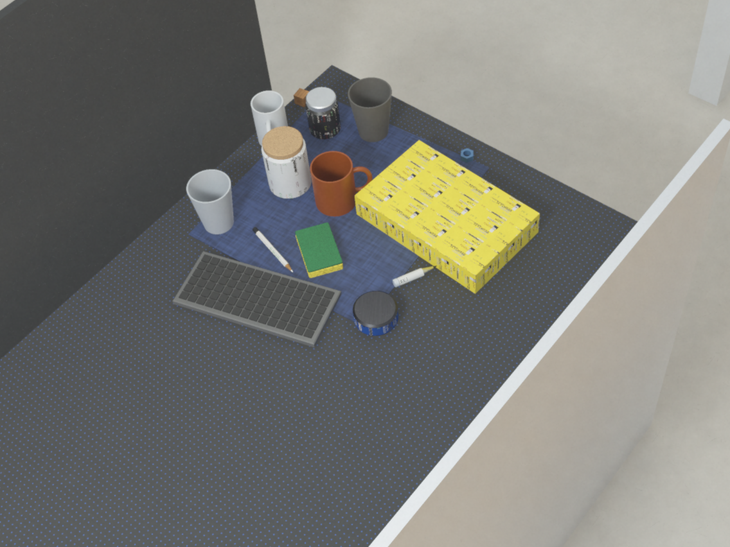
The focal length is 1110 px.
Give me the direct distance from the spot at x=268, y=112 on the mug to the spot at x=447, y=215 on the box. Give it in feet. Straight-line distance, the spot at x=268, y=112 on the mug to the spot at x=447, y=215 on the box: 1.5 ft.
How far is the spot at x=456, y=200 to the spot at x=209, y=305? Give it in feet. A string stretched from the spot at x=456, y=200 to the spot at x=209, y=305 would measure 1.7 ft.
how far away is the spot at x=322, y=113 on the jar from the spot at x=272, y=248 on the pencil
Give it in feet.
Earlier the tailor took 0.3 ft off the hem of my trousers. Straight-line distance, the spot at x=272, y=248 on the pencil to the spot at x=322, y=113 on the jar: 1.1 ft.
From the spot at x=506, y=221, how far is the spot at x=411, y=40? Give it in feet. In the real scene, the spot at x=506, y=221 and the spot at x=411, y=40 are separated by 5.3 ft, point to point.
